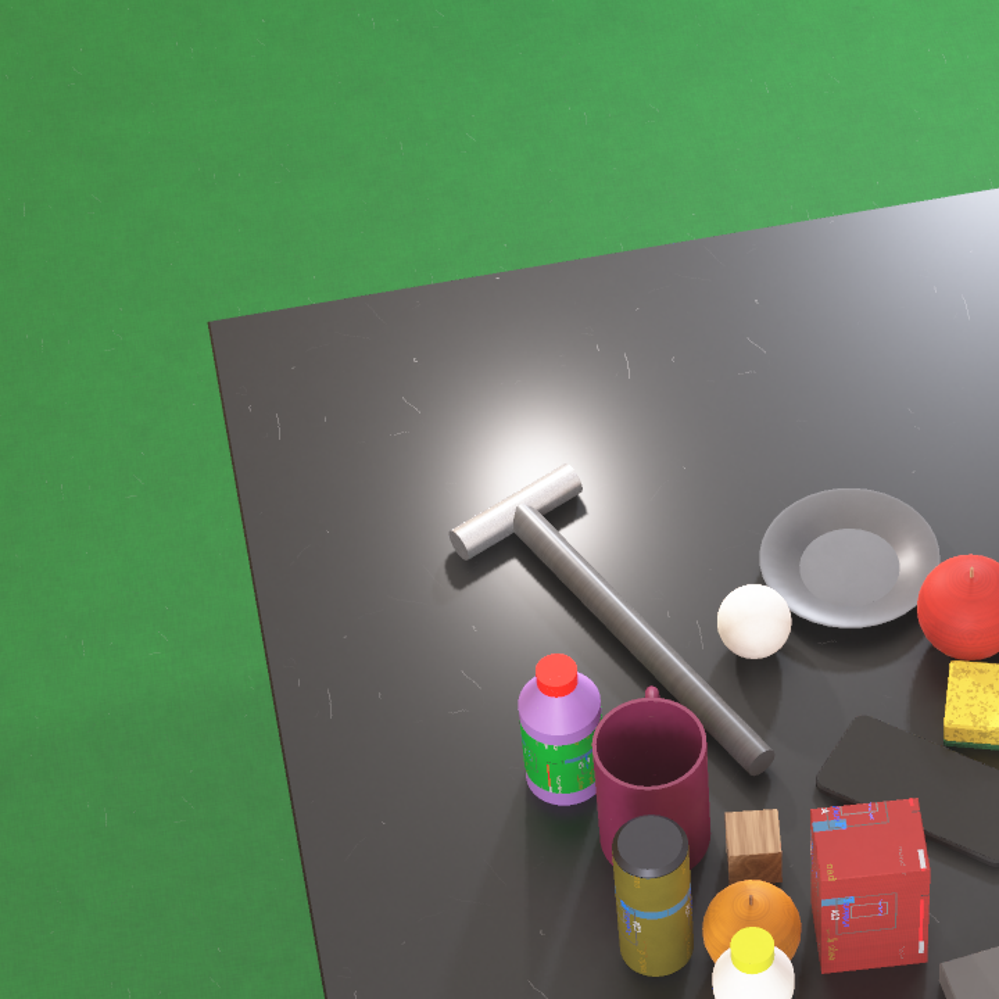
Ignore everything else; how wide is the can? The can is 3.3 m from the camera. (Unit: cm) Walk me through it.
Distance = 330.0 cm (your figure)
Edges: (616, 897), (690, 893)
Span in the image = sqrt((690 - 616)^2 + (897 - 893)^2) = 74 px
Focal length: about 3660 px
Actual span = distance * span in the image / focal length = 330.0 * 74 / 3660 = 6.7 cm
